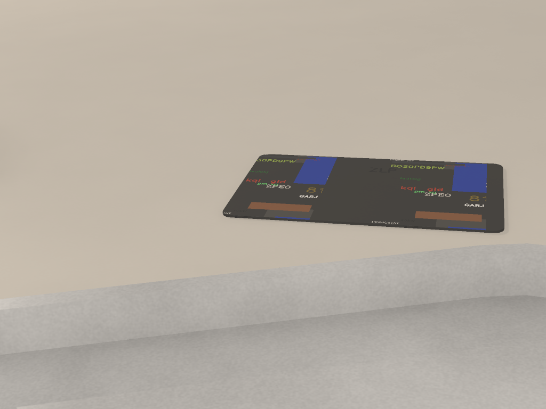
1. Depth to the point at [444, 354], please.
approximately 19.2 centimeters
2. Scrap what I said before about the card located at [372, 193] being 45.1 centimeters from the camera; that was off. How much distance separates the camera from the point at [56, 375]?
approximately 19.1 centimeters
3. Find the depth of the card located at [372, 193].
approximately 28.2 centimeters
